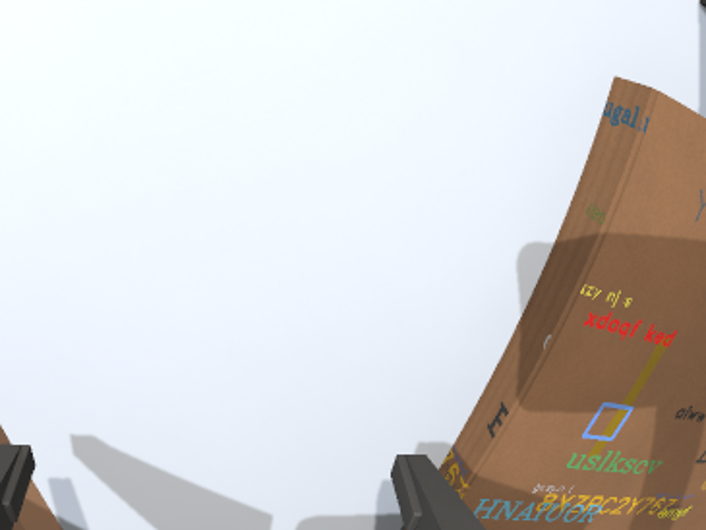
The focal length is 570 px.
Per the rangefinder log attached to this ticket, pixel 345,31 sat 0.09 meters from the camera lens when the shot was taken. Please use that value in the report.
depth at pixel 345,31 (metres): 0.09
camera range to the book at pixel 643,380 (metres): 0.119
